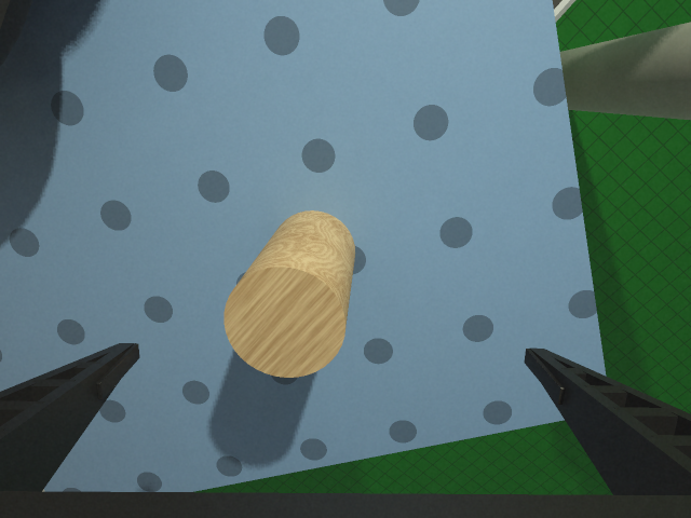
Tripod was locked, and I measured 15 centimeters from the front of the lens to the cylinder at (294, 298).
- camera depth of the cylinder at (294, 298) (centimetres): 15
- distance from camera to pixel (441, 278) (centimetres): 22
